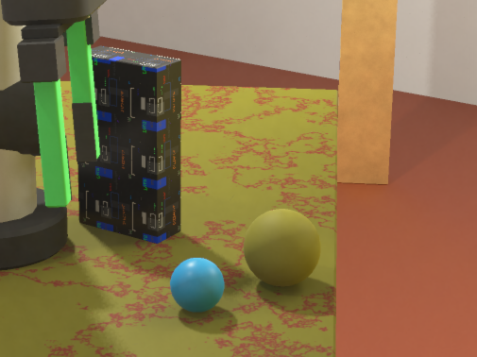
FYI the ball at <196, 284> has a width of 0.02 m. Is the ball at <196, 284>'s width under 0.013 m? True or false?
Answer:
False.
